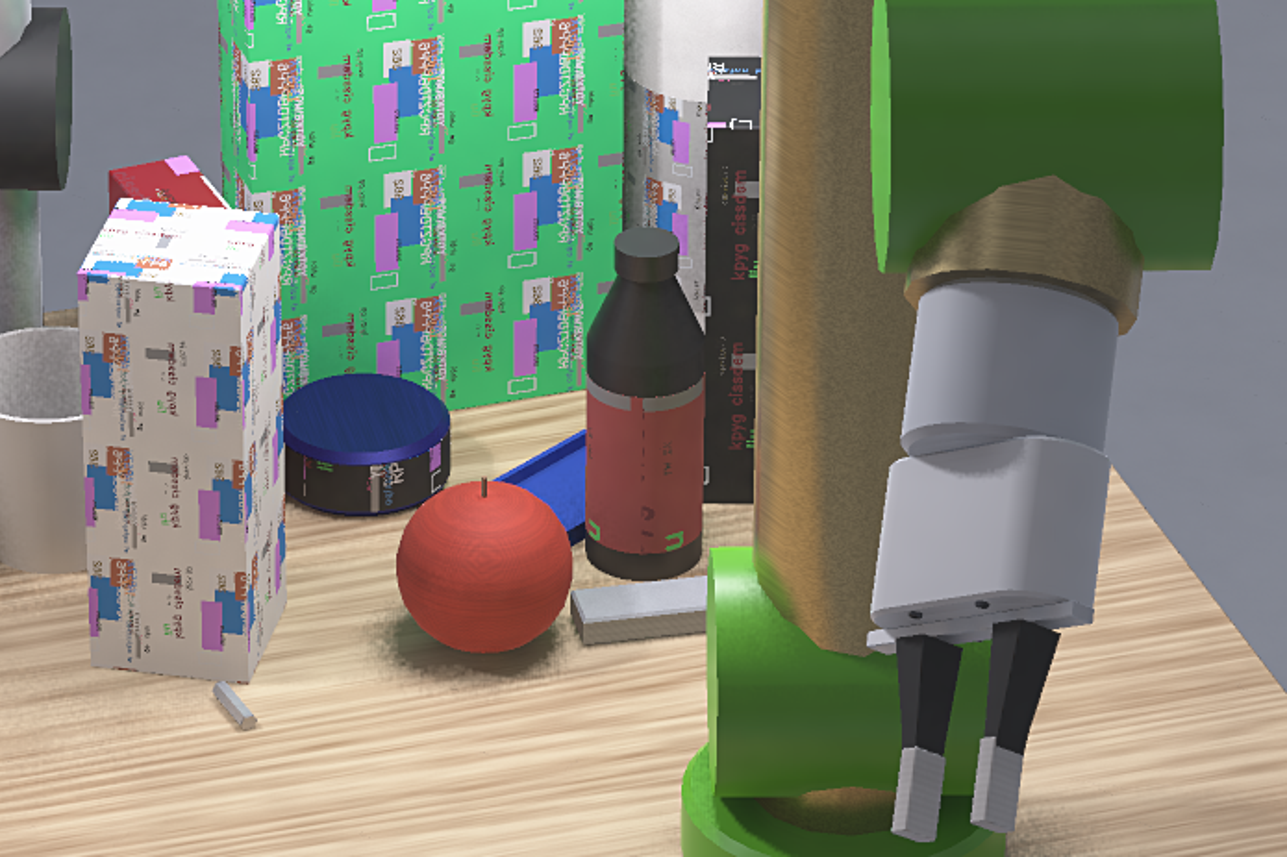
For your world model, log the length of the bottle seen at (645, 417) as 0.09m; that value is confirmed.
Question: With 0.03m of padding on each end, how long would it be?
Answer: 0.15m

